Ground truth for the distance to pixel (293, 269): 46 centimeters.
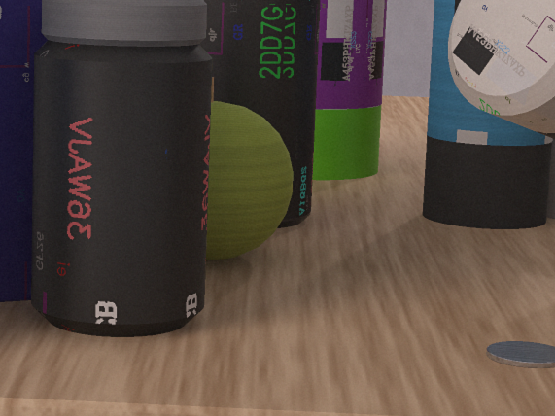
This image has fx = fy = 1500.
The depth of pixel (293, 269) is 46 centimeters.
